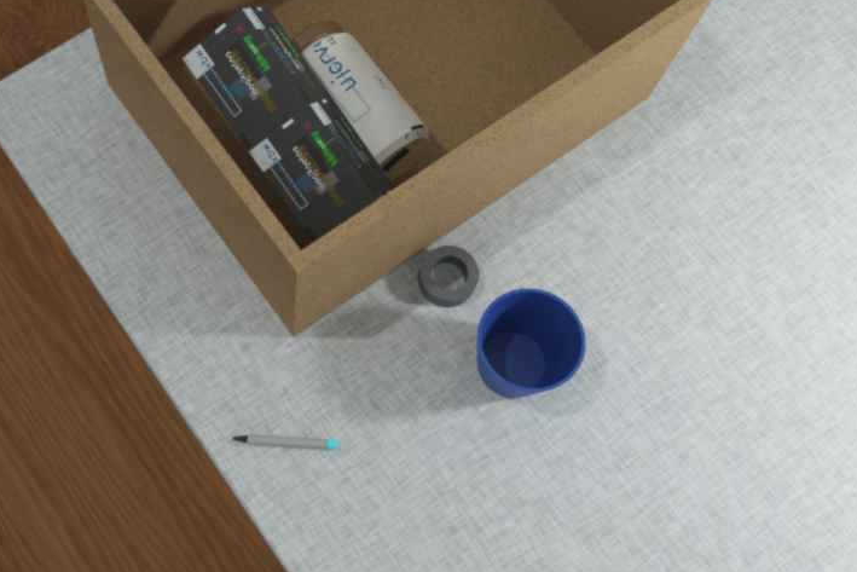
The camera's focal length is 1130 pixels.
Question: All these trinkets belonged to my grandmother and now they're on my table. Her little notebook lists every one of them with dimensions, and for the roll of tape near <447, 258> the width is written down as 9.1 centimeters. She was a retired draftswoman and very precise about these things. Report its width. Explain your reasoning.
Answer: True size ~ 9.1 cm, as given
There's nothing to calculate: the width is 9.1 cm.
